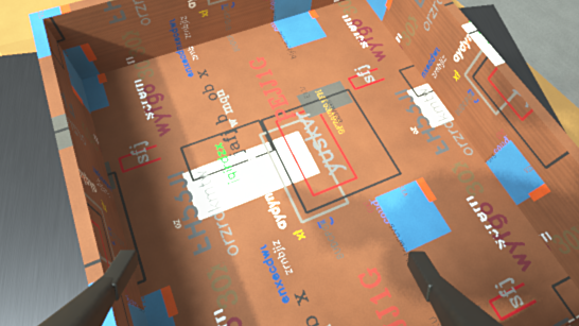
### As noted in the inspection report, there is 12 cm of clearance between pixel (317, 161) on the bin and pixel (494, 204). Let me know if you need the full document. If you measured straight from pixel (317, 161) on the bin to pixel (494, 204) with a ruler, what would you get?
12 cm

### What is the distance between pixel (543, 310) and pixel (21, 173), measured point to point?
33.8 cm

